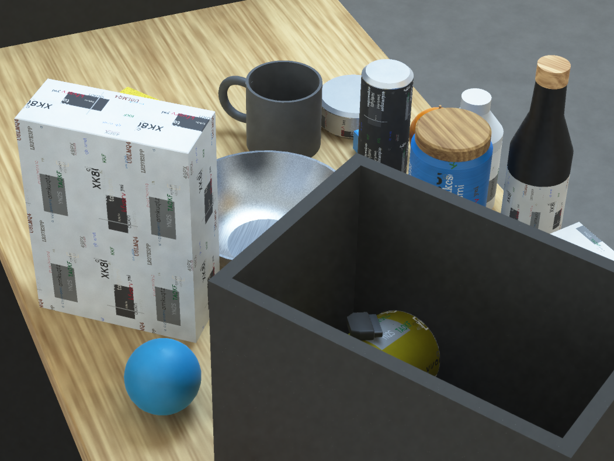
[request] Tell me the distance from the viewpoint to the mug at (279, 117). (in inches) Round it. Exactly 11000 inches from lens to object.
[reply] It looks closer to 59 inches, so I'd double-check that 11000 inches.
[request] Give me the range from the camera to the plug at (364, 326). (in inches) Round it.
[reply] 45 inches
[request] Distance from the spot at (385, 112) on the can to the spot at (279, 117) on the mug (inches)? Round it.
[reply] 5 inches
